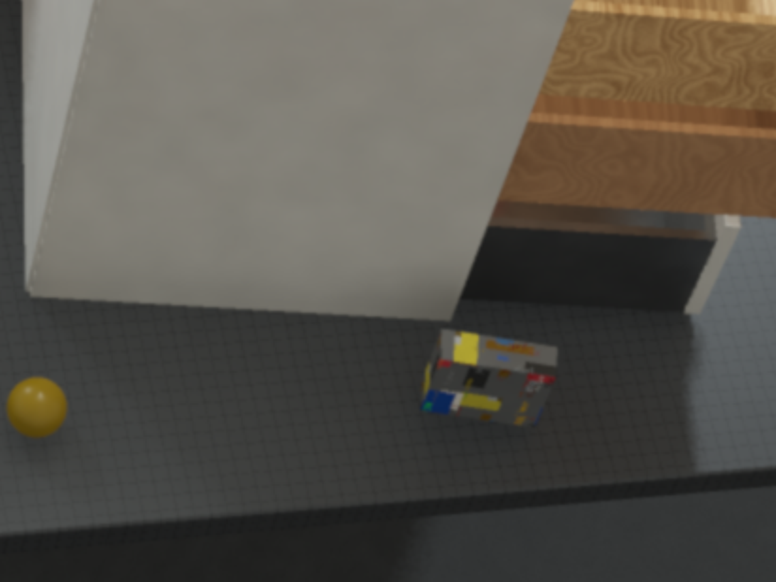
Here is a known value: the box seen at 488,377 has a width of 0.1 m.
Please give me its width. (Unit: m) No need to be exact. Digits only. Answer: 0.1
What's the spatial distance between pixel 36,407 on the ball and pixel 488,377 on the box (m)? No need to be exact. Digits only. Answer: 0.4
